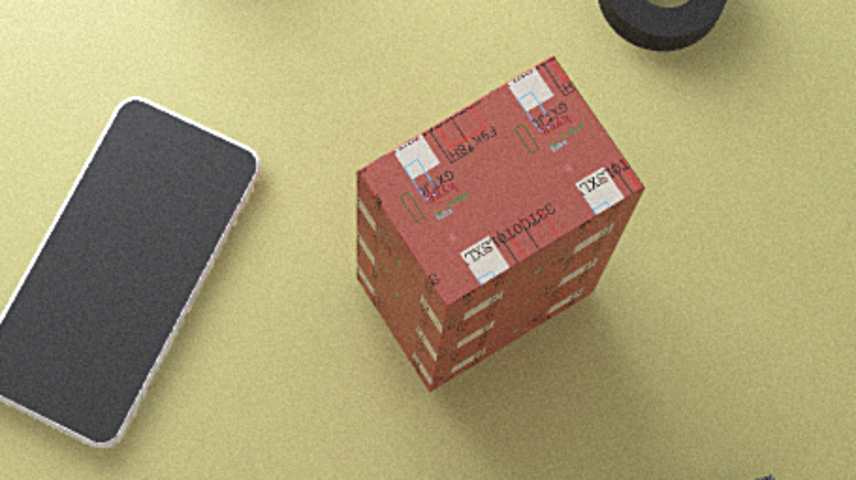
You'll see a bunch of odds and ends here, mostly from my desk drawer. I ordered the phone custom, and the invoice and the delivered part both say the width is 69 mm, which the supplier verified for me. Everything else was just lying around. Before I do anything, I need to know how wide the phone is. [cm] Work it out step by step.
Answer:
Physical span = 6.9 cm (given)
So the width is 6.9 cm.
